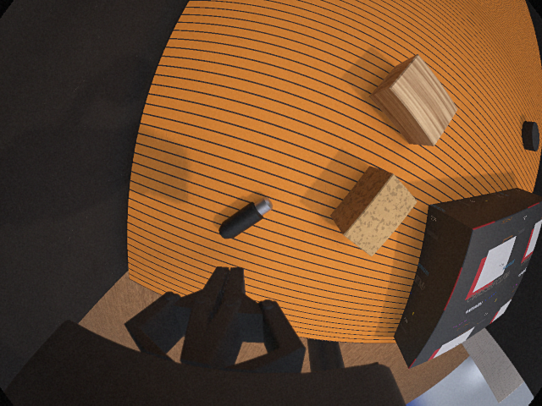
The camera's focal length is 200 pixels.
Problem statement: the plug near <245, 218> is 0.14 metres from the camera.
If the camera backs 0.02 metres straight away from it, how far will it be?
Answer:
0.16 metres
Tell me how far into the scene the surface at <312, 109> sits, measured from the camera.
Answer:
0.131 metres
